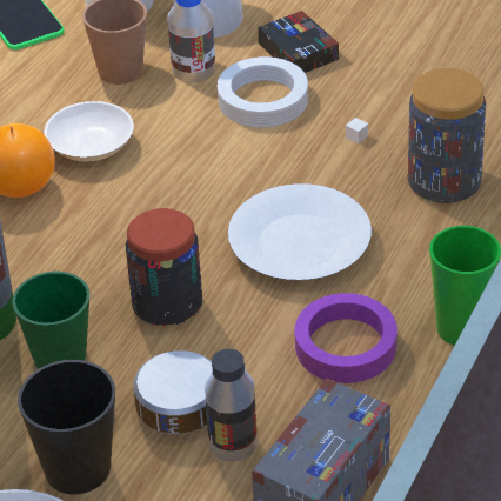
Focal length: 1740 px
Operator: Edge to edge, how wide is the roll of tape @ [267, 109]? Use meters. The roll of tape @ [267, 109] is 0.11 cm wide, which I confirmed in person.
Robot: About 0.11 metres, going by the photo. Is 0.11 cm a typo?
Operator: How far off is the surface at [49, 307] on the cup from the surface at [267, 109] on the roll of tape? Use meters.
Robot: Just about 0.4 metres.
